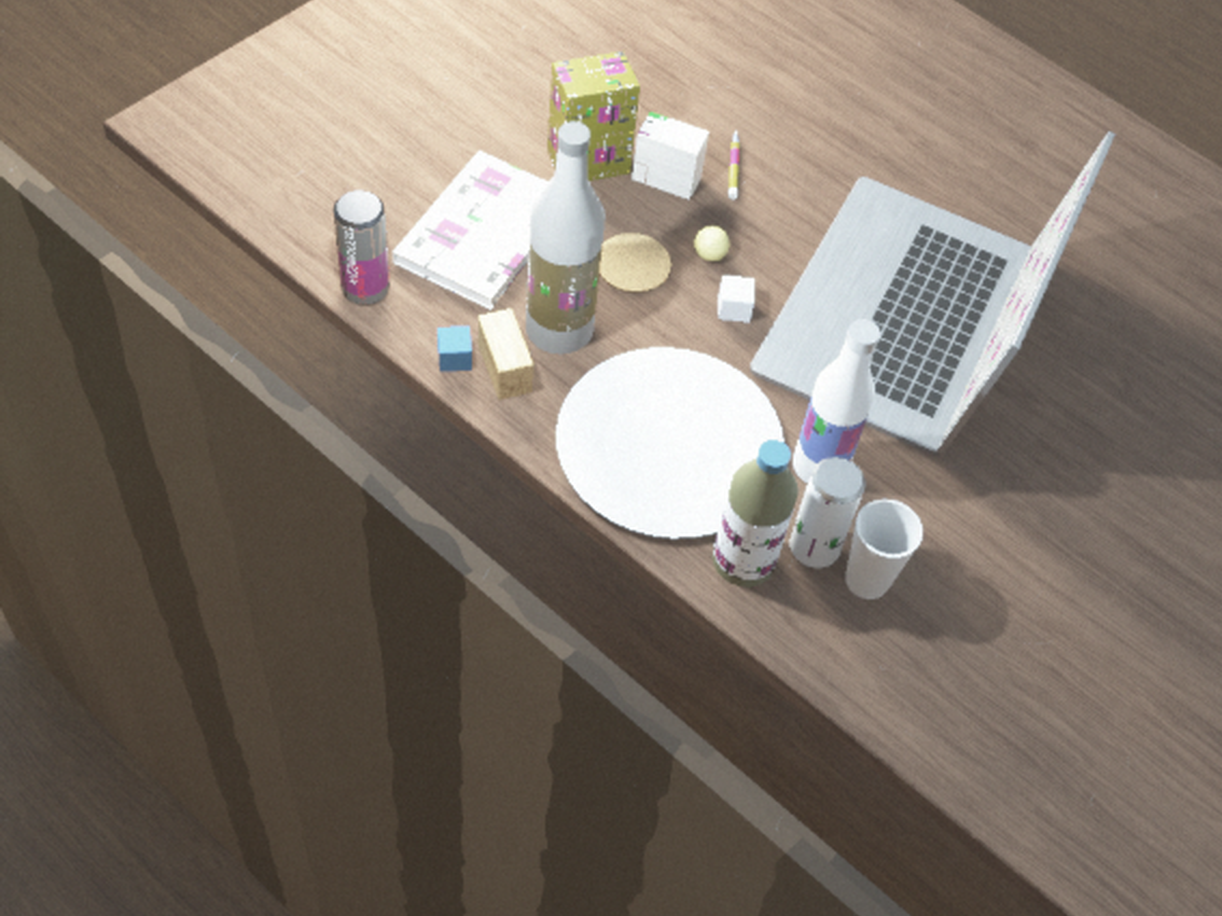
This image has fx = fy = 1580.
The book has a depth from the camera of 1.8 m.
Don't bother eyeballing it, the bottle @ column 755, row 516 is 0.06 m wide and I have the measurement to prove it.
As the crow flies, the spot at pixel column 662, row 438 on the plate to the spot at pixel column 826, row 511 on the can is 0.22 m.
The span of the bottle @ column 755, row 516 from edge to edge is 0.06 m.
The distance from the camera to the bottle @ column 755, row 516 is 1.41 m.
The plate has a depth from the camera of 1.6 m.
